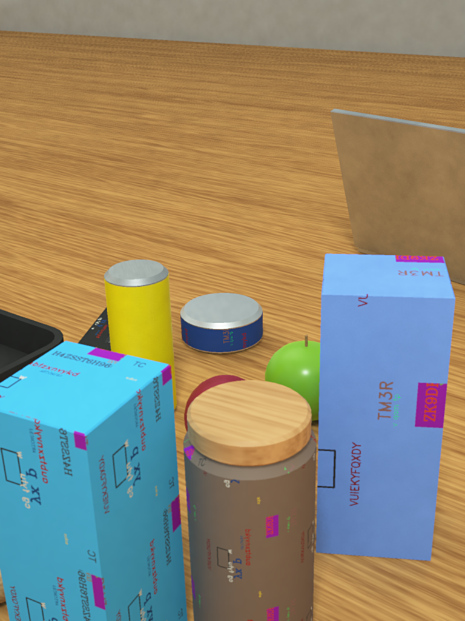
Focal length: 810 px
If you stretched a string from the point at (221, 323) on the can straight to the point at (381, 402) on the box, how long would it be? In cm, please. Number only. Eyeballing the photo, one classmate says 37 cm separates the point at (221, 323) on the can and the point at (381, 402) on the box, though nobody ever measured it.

32.8

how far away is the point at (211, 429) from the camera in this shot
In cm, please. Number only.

41.6

